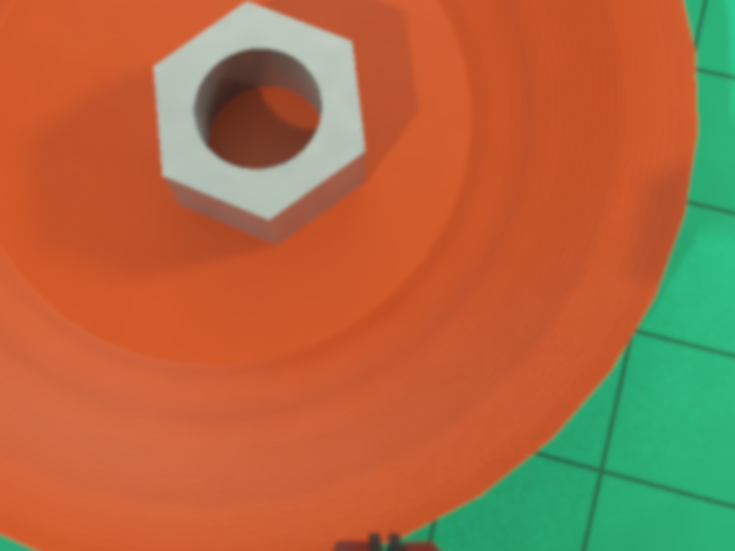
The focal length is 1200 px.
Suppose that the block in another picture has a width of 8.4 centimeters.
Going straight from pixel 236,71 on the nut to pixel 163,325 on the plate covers 4.4 centimeters.
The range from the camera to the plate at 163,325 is 19.9 centimeters.
